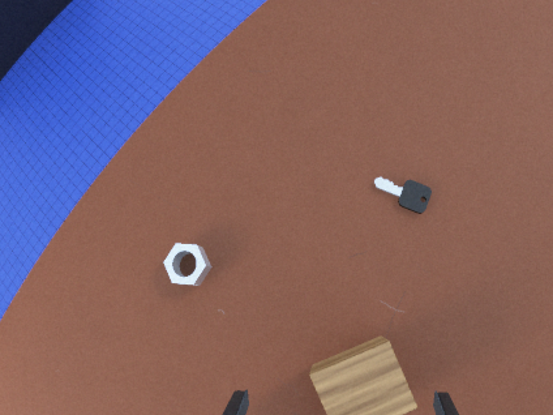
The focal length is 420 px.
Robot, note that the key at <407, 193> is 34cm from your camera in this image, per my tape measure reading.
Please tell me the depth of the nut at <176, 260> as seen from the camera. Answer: roughly 34.8cm
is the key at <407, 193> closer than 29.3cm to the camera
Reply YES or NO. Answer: NO
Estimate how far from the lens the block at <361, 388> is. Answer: roughly 26.5cm
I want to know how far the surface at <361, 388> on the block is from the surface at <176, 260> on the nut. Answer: roughly 18.2cm
